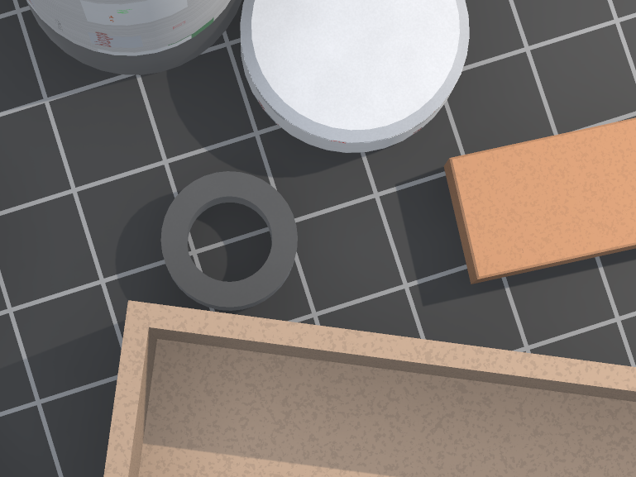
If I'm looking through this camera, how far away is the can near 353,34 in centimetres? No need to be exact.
79 cm
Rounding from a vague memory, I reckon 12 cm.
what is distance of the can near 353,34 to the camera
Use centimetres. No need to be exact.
79 cm
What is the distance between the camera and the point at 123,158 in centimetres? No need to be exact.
82 cm
